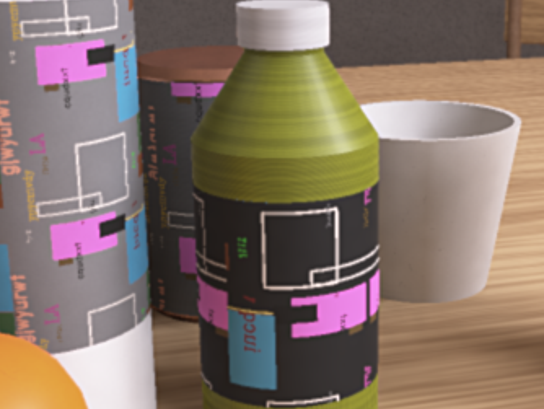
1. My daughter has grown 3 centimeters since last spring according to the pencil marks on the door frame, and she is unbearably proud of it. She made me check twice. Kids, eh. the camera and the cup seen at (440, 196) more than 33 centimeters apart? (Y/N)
Y
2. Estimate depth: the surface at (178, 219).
Roughly 47 centimeters
